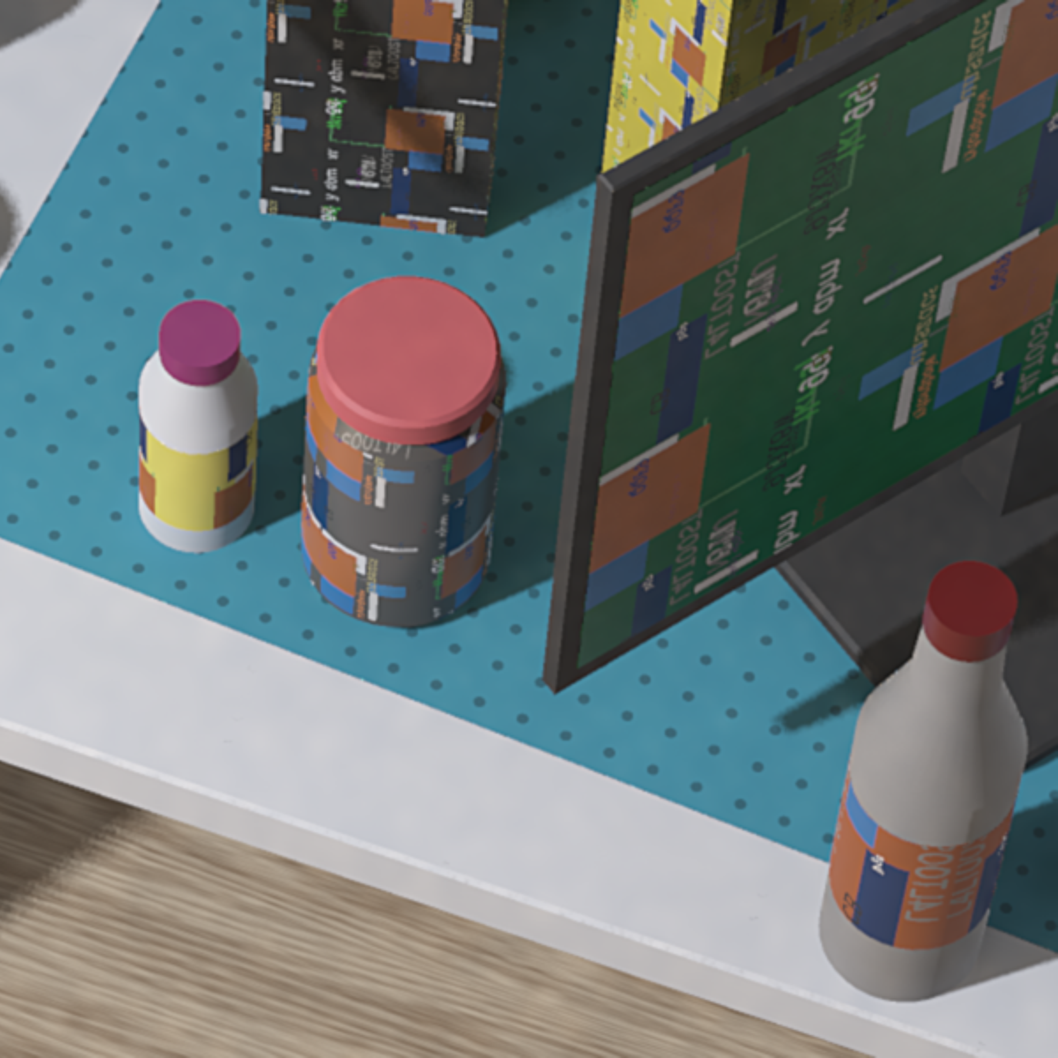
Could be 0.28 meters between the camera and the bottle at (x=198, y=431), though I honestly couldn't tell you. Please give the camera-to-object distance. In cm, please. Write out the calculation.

Real span ≈ 4.3 cm
Endpoints: (140, 425), (256, 425)
Span in the image = 256 - 140 = 116 px
Focal length ≈ 6210 px
Distance = focal length × real span / span in the image = 6210 × 4.3 / 116 = 230.2 cm
